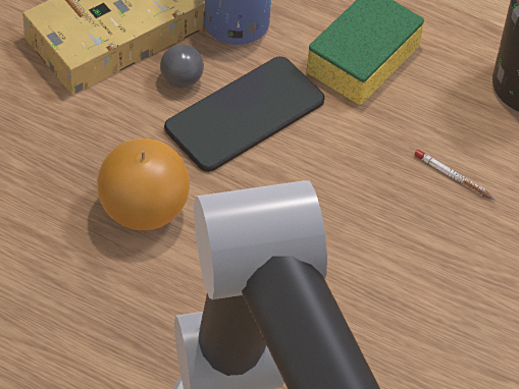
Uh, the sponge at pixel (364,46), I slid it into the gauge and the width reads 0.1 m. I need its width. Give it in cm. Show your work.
Real size = 10.0 cm (given)
There's nothing to calculate: the width is 10.0 cm.
